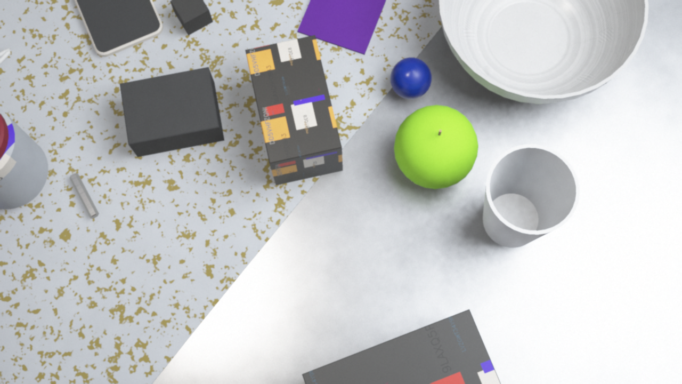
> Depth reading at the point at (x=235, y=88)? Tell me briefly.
Maybe 92.2 cm.
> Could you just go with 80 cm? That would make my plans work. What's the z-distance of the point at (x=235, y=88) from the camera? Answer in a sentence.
I'd say 92.2 cm.
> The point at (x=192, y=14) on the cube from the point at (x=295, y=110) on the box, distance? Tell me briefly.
16.4 cm or so.
